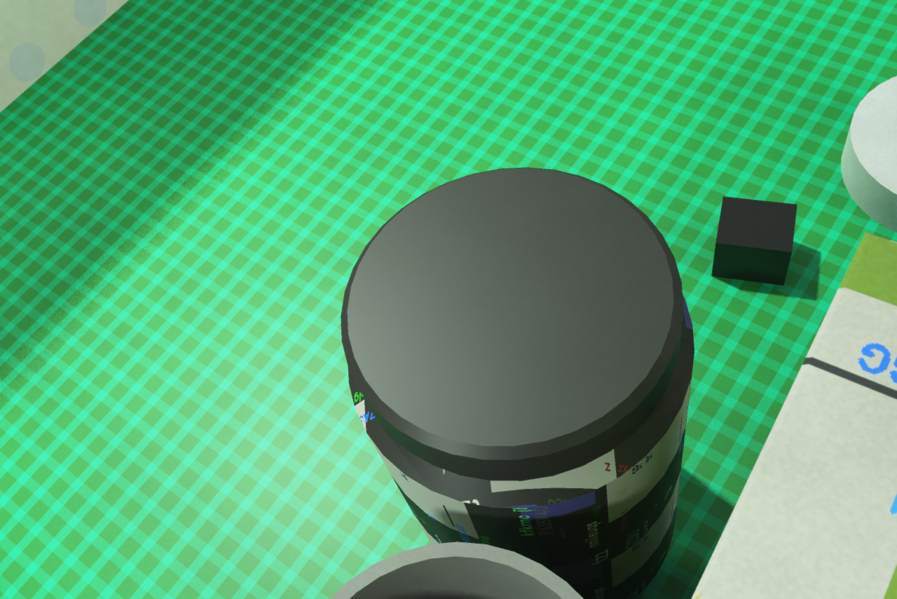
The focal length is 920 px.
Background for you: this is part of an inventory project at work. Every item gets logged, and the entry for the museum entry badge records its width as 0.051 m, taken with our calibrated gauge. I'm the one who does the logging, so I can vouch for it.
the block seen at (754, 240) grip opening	0.025 m
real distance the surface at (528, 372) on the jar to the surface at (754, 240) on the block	0.17 m
